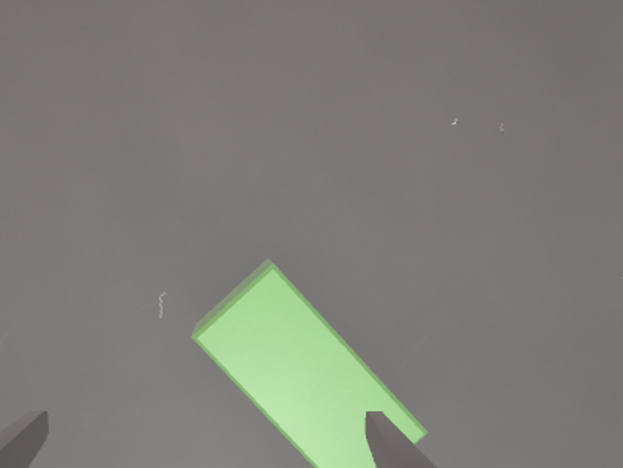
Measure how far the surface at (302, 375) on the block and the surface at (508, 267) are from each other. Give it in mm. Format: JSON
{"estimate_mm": 66}
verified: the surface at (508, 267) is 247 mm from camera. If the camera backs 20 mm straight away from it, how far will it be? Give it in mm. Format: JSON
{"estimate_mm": 267}
